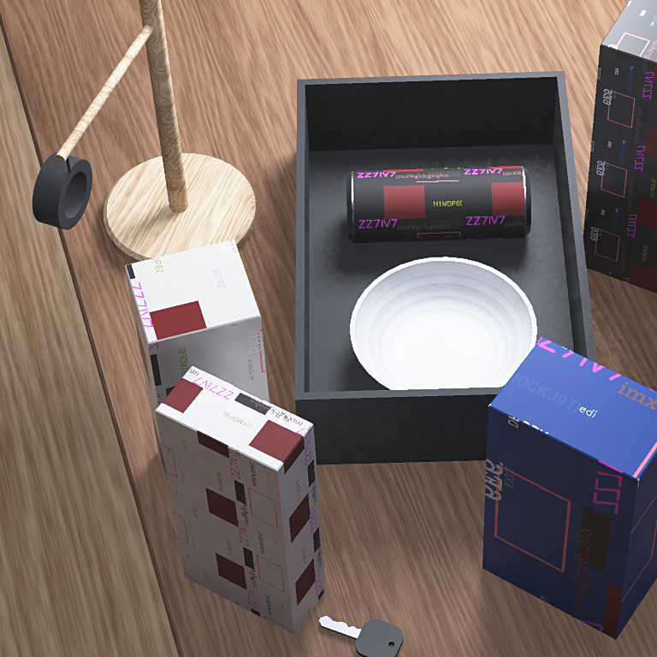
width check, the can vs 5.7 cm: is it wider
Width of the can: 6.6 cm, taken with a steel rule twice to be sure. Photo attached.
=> Yep
